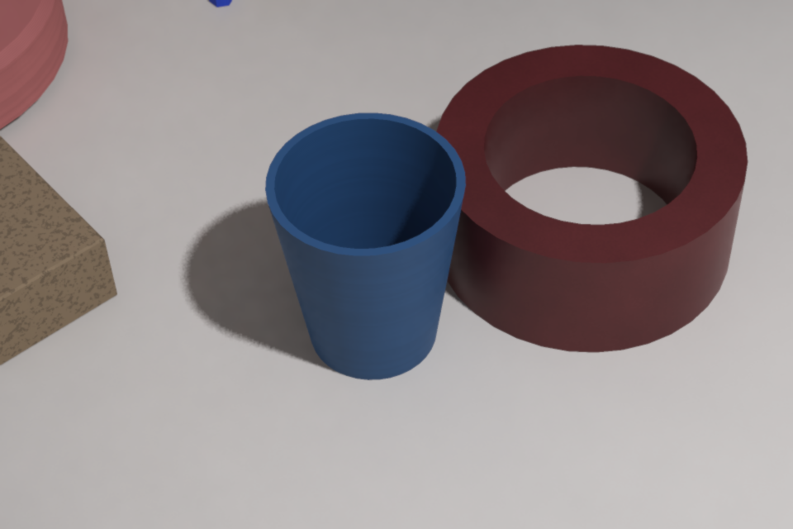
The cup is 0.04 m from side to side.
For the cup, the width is 0.04 m.
